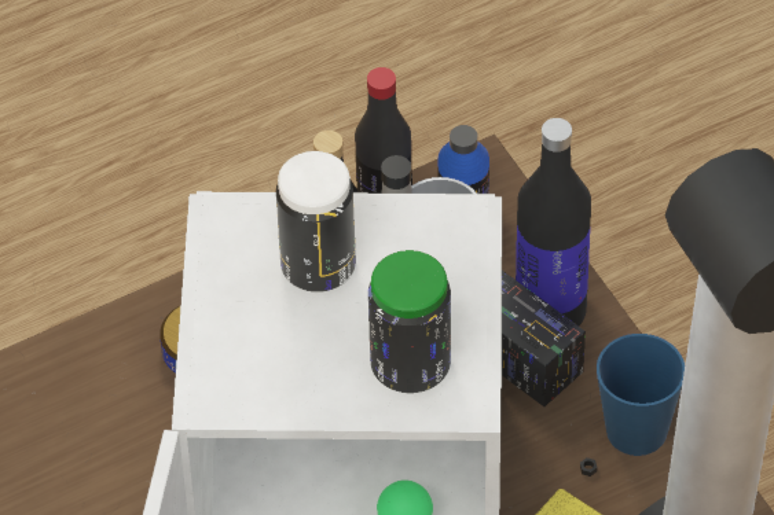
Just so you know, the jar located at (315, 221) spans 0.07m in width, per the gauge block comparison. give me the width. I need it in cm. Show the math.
Real size ~ 7.0 cm (as stated)
So the width is 7.0 cm.
